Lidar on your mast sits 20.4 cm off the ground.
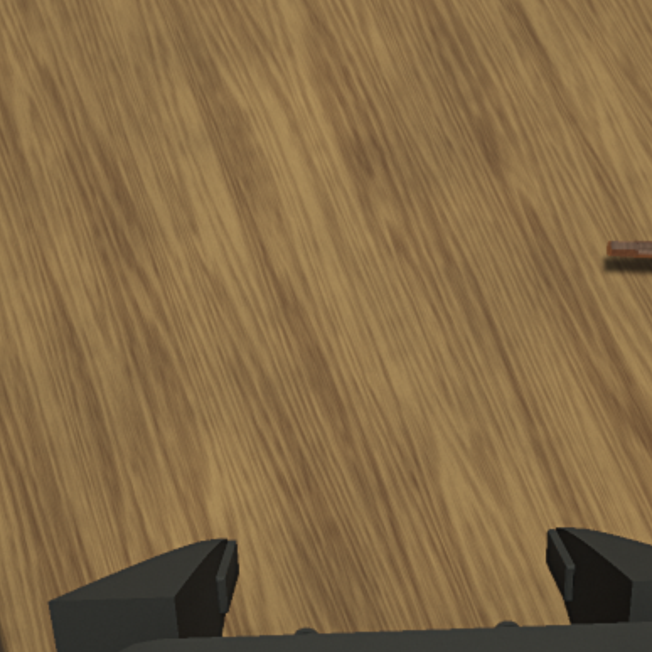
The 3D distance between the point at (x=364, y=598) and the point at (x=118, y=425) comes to 10.4 cm.
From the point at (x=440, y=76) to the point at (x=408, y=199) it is 5.7 cm.
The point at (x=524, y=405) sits 25.9 cm from the camera.
